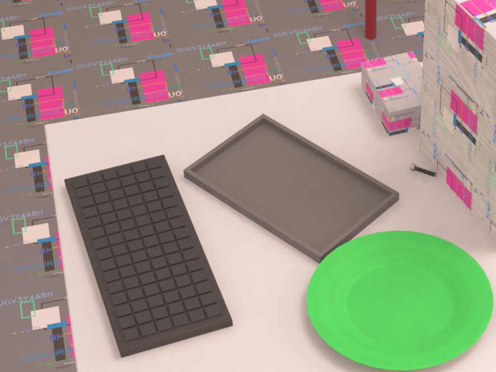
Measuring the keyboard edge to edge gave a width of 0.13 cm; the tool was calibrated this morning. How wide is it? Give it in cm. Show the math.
0.13 cm can't be right, so I'll go by the picture.
Distance ≈ 154.4 cm
Opposite edges: (92, 270), (197, 236)
Apparent span = √((197 − 92)² + (270 − 236)²) = 110 px
Focal length ≈ 1300 px
Physical span = distance × apparent span / focal length = 154.4 × 110 / 1300 = 13.1 cm
